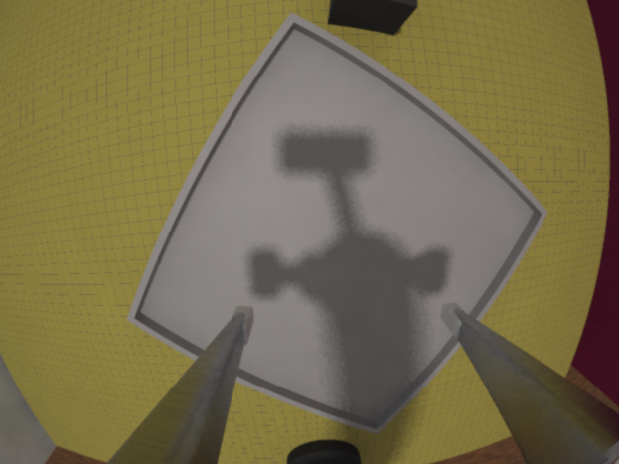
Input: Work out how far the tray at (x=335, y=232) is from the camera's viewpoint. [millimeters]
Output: 232 mm
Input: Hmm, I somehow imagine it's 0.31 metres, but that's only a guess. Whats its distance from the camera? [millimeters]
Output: 232 mm
